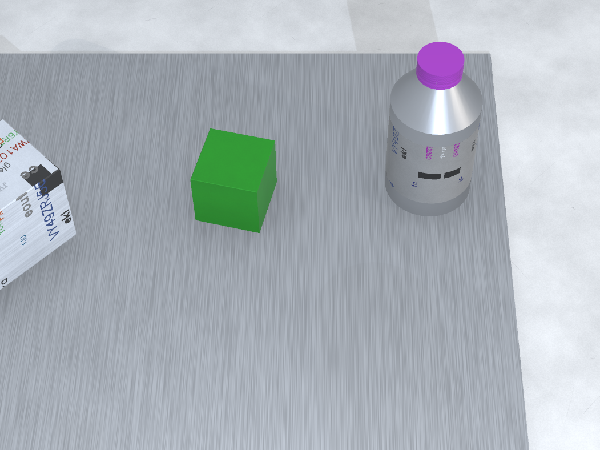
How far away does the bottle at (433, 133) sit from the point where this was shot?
That's 840 millimetres.

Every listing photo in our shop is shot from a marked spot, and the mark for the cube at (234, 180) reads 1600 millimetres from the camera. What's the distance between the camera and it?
It's 1600 millimetres, as stated.

